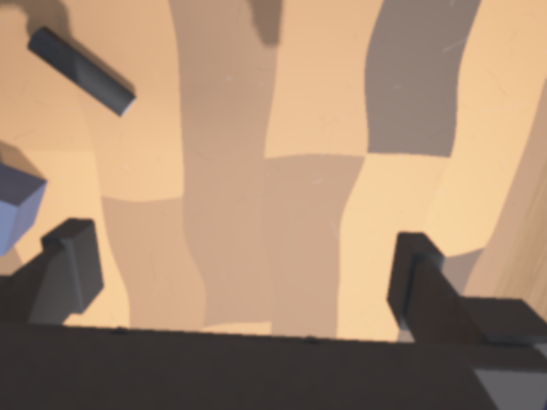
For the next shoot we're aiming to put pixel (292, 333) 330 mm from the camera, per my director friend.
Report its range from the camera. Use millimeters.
About 282 mm.

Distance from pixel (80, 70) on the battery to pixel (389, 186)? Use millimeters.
About 189 mm.

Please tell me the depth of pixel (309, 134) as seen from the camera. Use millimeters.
About 206 mm.

